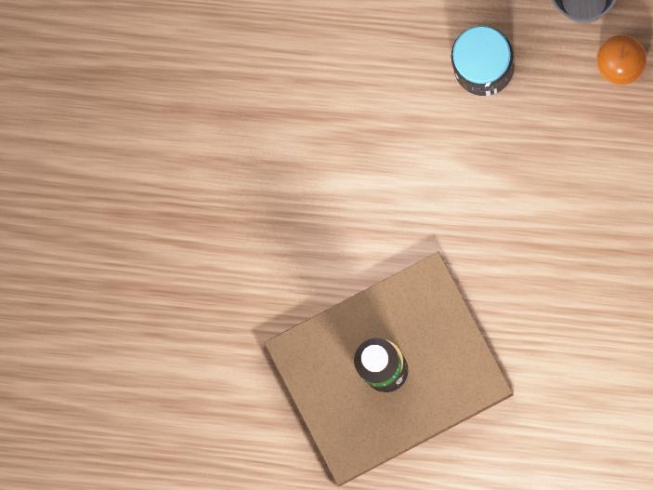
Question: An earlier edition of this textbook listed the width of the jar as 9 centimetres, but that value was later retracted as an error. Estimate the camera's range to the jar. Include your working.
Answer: True span ≈ 7.3 cm
Edges: (451, 60), (513, 60)
Apparent span = 513 - 451 = 62 px
Focal length ≈ 4130 px
Distance from the camera = focal length * true span / apparent span = 4130 * 7.3 / 62 = 486.3 cm
